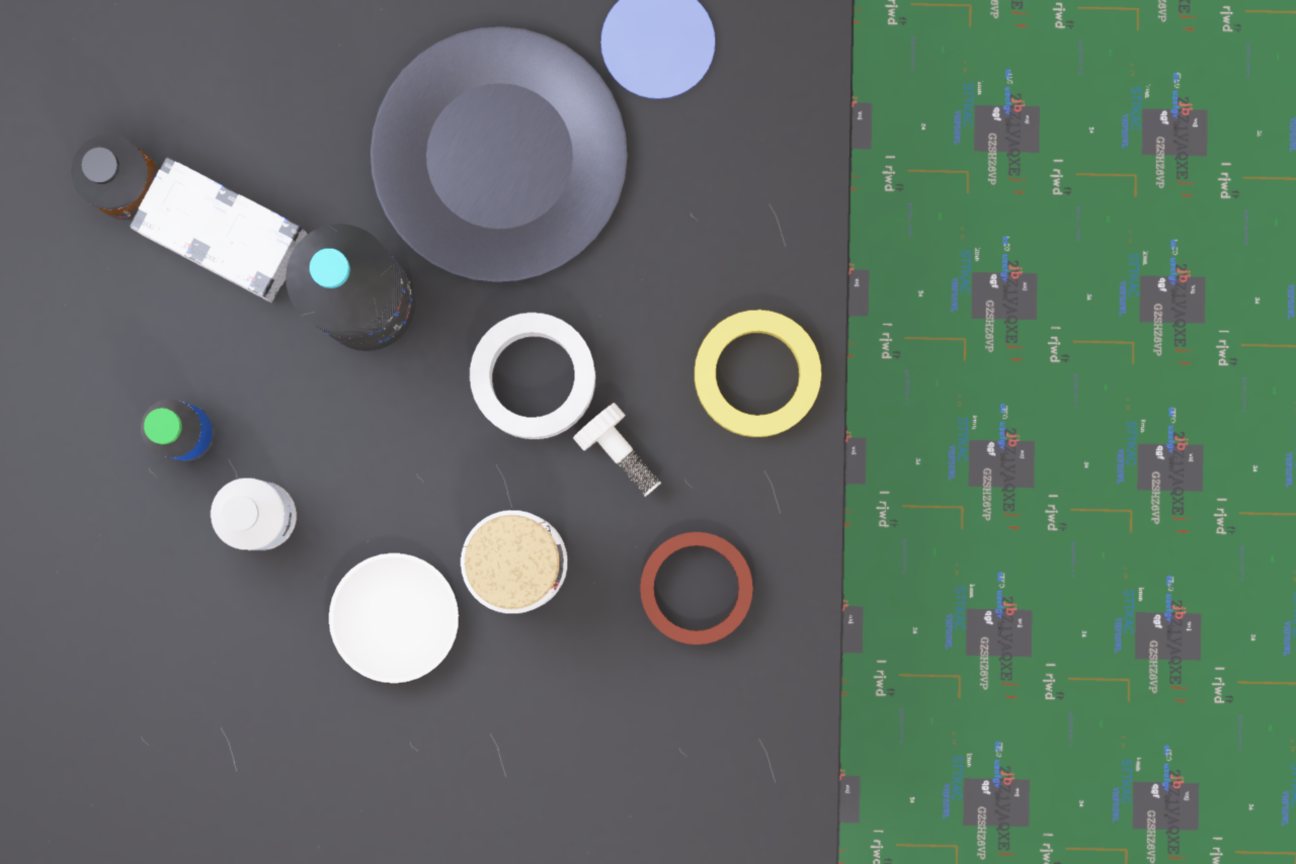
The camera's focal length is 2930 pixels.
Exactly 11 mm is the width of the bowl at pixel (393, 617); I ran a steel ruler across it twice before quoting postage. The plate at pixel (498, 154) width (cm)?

About 23 cm.

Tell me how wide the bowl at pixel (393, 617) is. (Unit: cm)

11 mm can't be right. It looks like about 11 cm.

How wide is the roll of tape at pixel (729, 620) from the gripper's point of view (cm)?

About 10 cm.

